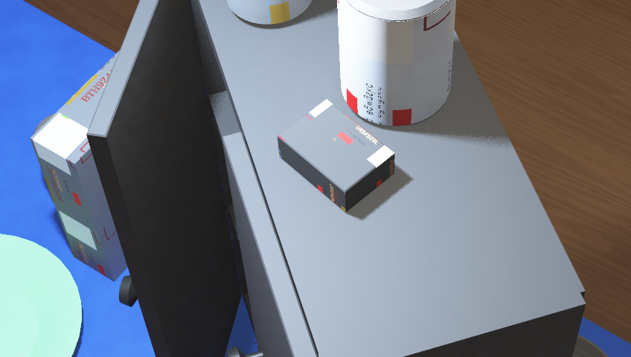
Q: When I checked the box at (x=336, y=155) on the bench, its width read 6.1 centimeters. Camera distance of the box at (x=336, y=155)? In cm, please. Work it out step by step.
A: Physical size: about 6.1 cm, as given
Opposite edges: (297, 121), (375, 187)
Size in pixels = sqrt((375 - 297)^2 + (187 - 121)^2) = 102 px
Focal length: about 1240 px
Depth = focal length * physical size / size in pixels = 1240 * 6.1 / 102 = 74.2 cm
